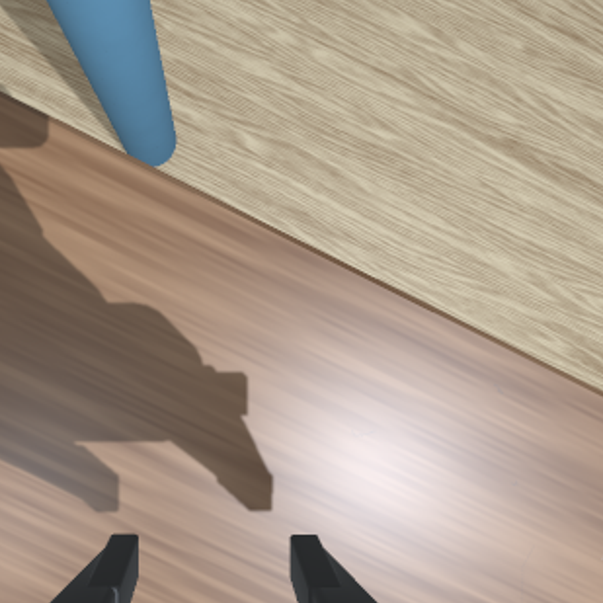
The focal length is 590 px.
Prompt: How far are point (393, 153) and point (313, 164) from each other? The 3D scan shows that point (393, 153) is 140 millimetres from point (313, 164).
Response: 140 millimetres.

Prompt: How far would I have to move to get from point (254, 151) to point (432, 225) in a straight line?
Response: 336 millimetres.

